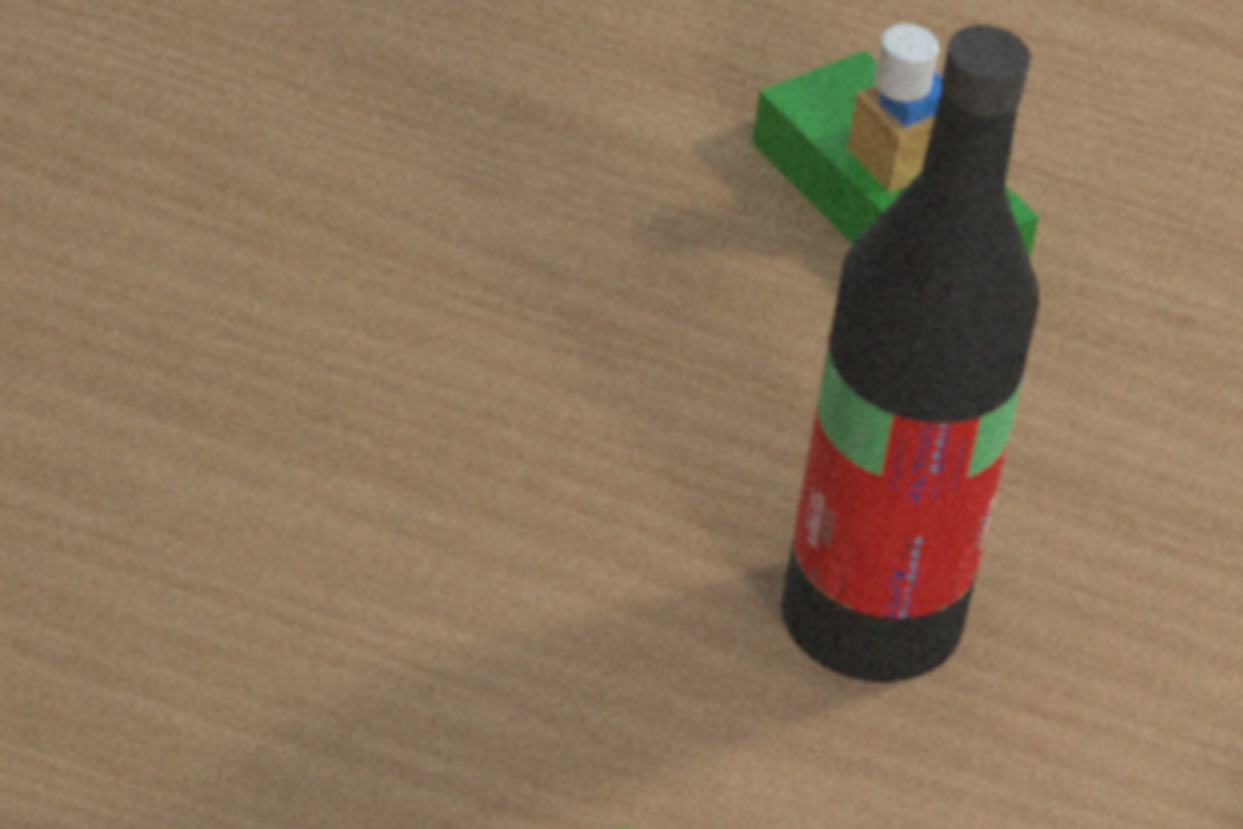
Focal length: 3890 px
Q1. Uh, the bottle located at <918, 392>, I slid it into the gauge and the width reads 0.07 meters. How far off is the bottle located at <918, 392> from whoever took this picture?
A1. 1.36 meters.

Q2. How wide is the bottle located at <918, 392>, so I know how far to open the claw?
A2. 0.07 meters.

